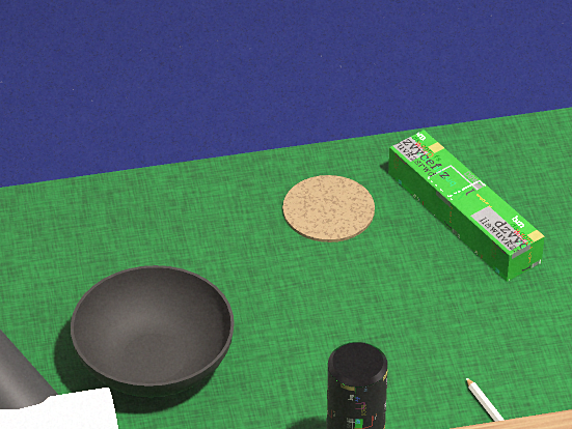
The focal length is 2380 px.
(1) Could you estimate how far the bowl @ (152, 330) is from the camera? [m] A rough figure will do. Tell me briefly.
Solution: Roughly 2.3 m.
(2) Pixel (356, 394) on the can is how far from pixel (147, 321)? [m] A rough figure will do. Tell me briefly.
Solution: Roughly 0.3 m.
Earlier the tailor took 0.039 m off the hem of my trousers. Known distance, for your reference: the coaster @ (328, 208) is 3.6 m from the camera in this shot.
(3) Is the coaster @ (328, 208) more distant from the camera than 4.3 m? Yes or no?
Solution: No.
